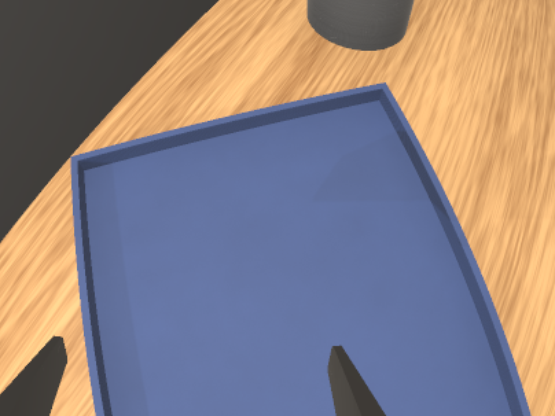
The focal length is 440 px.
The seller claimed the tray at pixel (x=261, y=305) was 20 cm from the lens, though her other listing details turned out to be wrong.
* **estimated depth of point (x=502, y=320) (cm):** 22.9
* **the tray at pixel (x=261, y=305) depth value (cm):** 23
